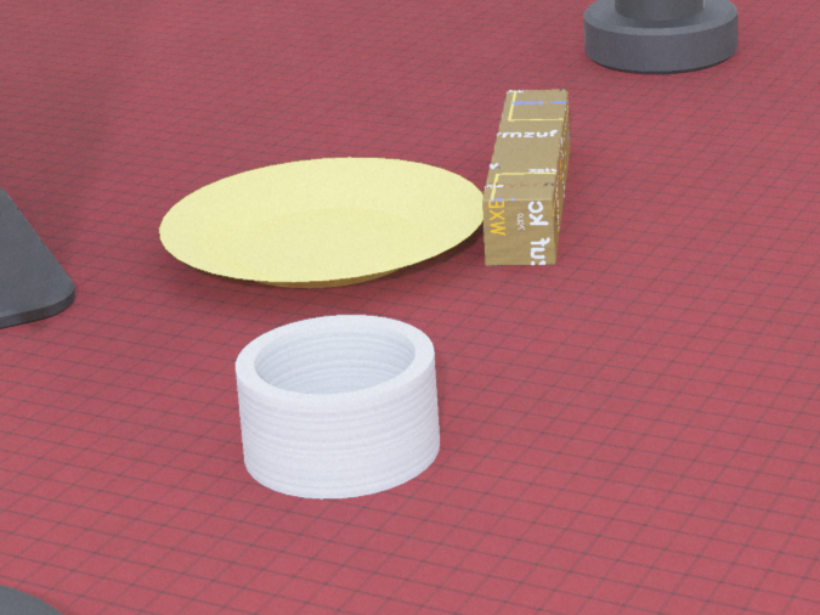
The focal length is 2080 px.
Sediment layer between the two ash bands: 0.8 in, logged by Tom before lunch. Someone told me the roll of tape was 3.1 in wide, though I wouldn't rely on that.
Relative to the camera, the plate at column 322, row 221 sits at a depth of 49.5 in.
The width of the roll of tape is 3.6 in.
